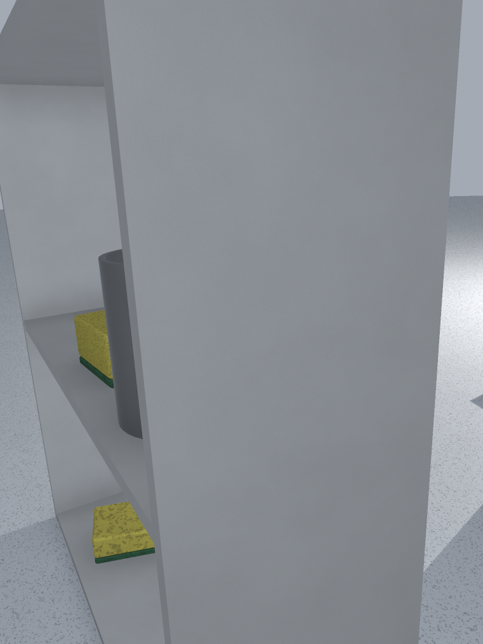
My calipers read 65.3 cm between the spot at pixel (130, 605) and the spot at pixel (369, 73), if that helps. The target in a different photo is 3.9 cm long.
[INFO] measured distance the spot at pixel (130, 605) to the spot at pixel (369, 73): 65.3 cm
